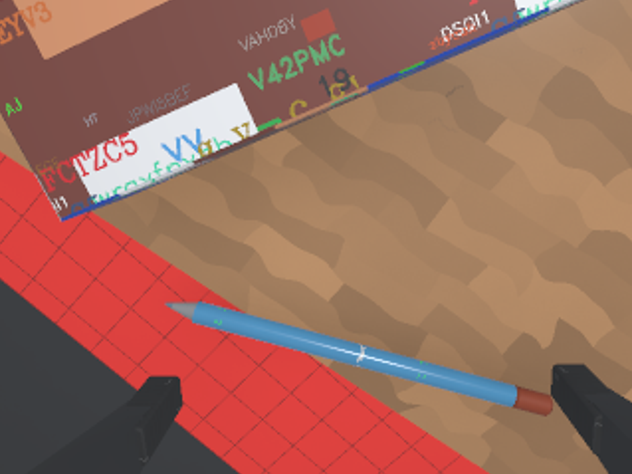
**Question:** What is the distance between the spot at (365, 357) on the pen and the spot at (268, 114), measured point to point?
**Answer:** 8.5 cm

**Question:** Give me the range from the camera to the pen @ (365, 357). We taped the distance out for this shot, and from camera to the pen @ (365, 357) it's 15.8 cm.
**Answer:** 15.8 cm

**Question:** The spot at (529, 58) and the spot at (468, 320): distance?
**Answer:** 8.2 cm

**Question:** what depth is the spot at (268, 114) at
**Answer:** 11.2 cm

